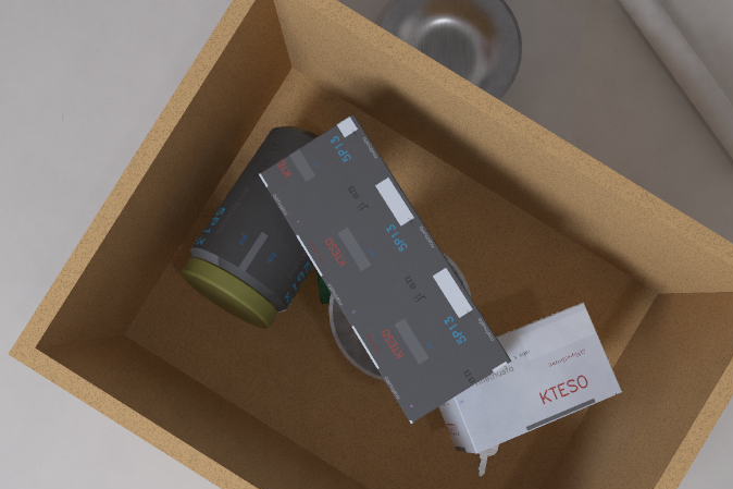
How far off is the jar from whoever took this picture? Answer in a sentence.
The depth at the jar is 66.7 cm.
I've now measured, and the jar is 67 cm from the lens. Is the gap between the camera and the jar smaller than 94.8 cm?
Yes.
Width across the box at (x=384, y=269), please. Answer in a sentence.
The span of the box at (x=384, y=269) from edge to edge is 7.4 cm.
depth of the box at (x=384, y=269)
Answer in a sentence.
The box at (x=384, y=269) is at a depth of 58.7 cm.
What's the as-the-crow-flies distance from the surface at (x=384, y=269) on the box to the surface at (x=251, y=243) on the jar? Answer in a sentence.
The segment joining the surface at (x=384, y=269) on the box and the surface at (x=251, y=243) on the jar has a length of 12.8 cm.
